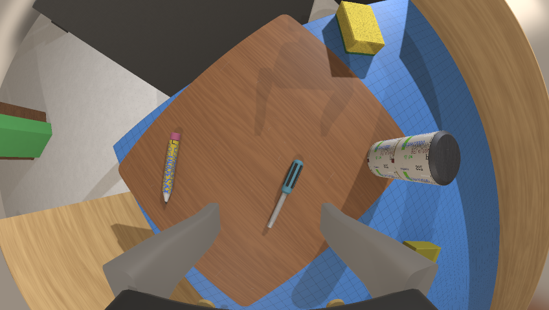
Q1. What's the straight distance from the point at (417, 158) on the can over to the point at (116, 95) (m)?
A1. It comes to 1.432 m.

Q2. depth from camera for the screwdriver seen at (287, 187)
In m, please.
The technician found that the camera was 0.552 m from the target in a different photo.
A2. 0.248 m from the camera.

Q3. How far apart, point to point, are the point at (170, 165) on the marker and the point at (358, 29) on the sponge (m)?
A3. My estimate is 0.337 m.

